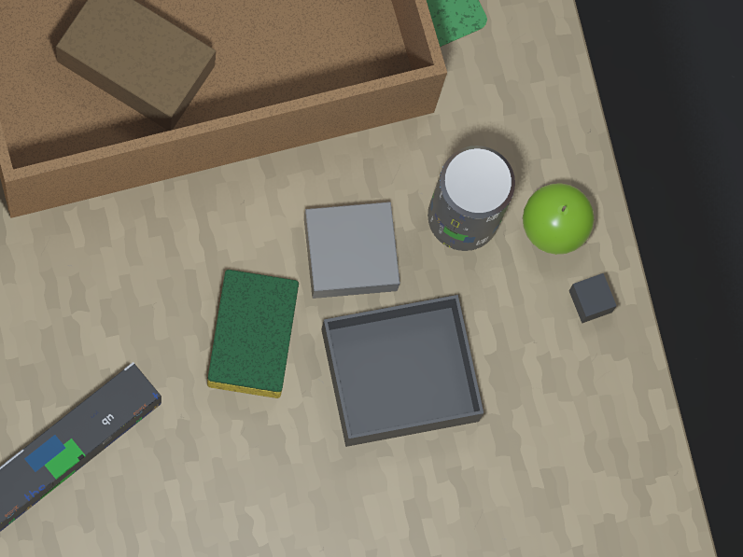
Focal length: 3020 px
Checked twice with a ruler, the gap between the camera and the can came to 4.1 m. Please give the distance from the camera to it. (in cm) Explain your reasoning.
Distance = 410.0 cm, as given
There's nothing to calculate: the depth is 410.0 cm.
